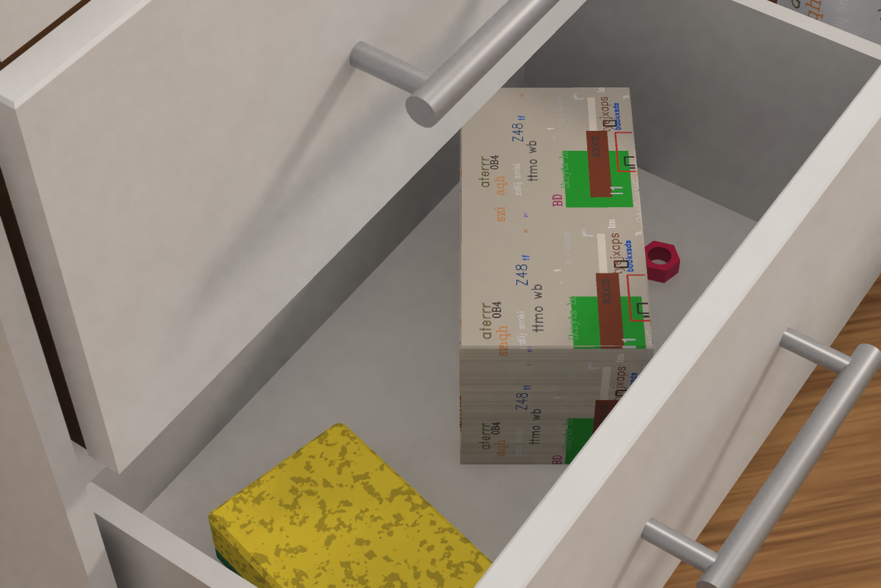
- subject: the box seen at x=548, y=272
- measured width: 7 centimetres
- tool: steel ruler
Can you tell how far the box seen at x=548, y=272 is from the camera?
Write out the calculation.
Actual size ≈ 7.0 cm (your figure)
Endpoints: (460, 276), (646, 276)
Size in pixels = 646 − 460 = 186 px
Focal length ≈ 1650 px
Distance = focal length × actual size / size in pixels = 1650 × 7.0 / 186 = 62.1 cm
